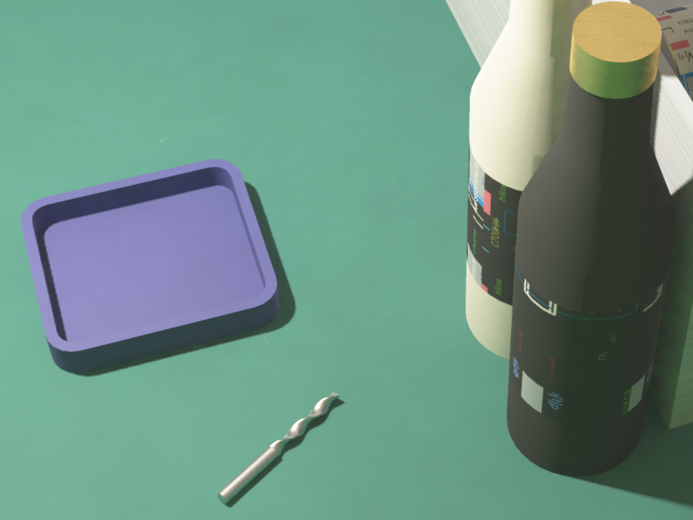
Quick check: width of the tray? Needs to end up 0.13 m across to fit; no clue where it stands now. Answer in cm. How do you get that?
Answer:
Distance ≈ 78.0 cm
Endpoints: (36, 292), (261, 235)
Span in pixels = √((261 - 36)² + (292 - 235)²) = 232 px
Focal length ≈ 1690 px
True span = distance · span in pixels / focal length = 78.0 · 232 / 1690 = 10.7 cm
